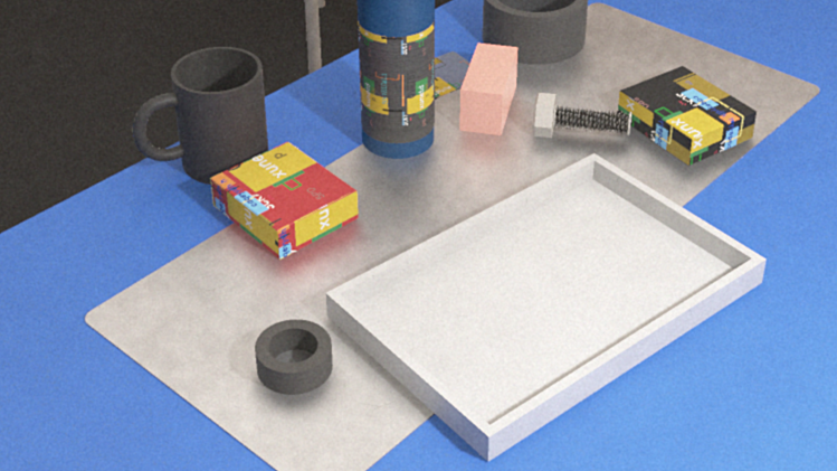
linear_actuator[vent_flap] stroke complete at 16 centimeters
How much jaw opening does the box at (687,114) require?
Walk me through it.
Distance ~ 106.8 cm
Edges: (635, 84), (733, 144)
Size in the image = sqrt((733 - 635)**2 + (144 - 84)**2) = 115 px
Focal length ~ 1310 px
Physical size = distance * size in the image / focal length = 106.8 * 115 / 1310 = 9.4 cm
